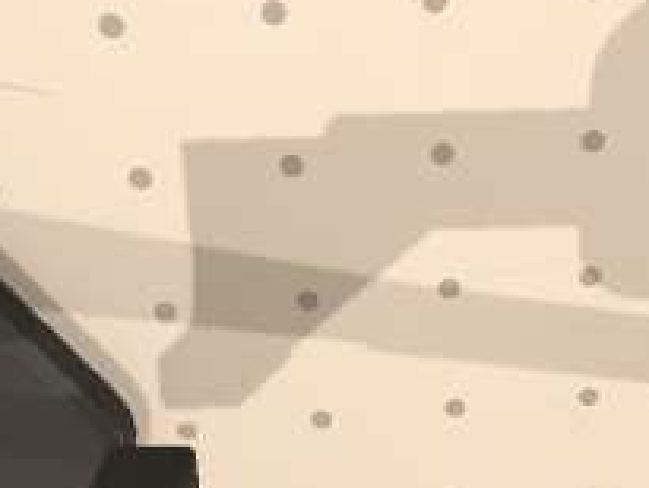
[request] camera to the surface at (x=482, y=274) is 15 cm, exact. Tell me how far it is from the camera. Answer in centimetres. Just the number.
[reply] 15
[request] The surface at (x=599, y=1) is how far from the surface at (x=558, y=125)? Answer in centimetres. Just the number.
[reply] 1.8
